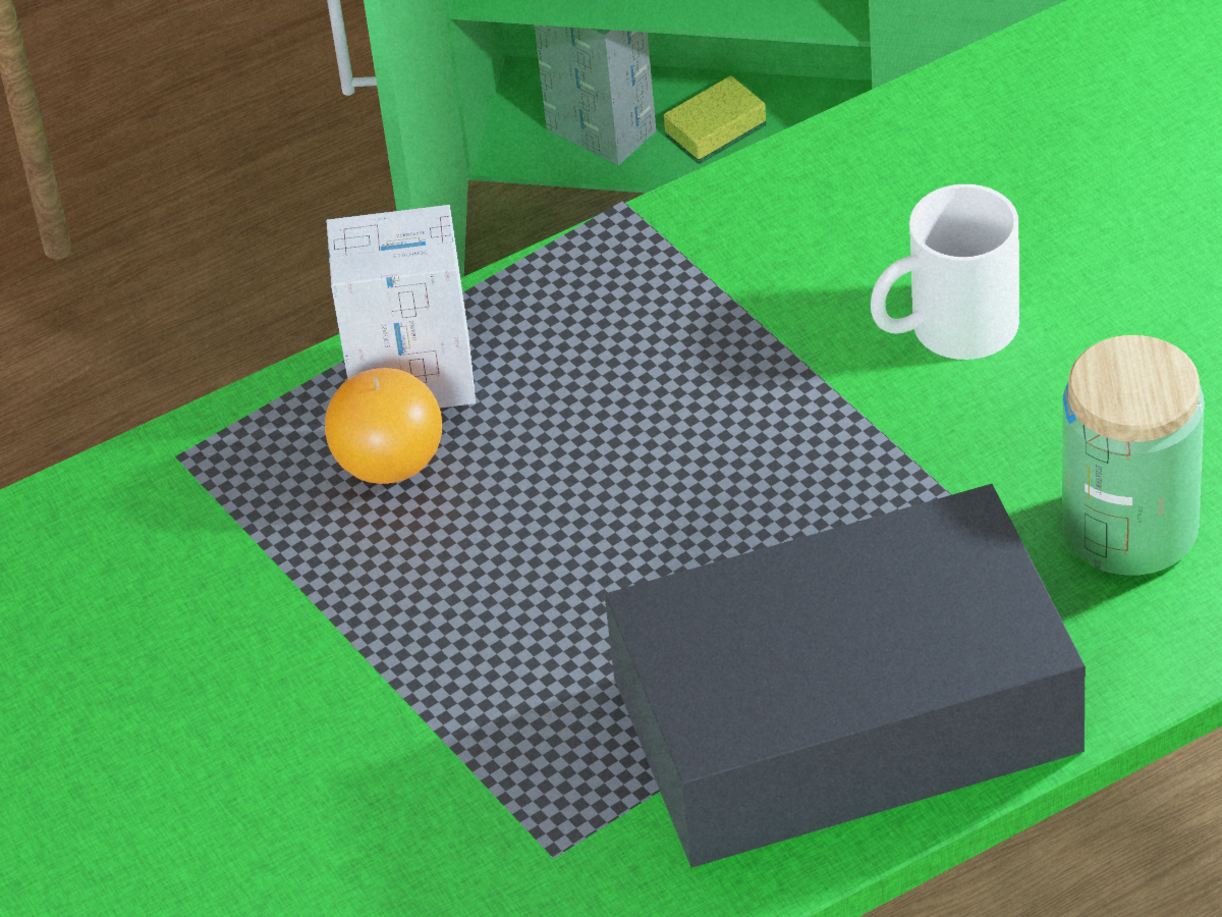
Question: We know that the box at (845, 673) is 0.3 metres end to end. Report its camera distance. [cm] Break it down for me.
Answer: Physical size = 30.0 cm (your figure)
Opposite edges: (637, 733), (1056, 610)
Size in the image = √((1056 − 637)² + (733 − 610)²) = 437 px
Focal length ≈ 4220 px
Depth = focal length × physical size ÷ size in the image = 4220 × 30.0 ÷ 437 = 289.7 cm
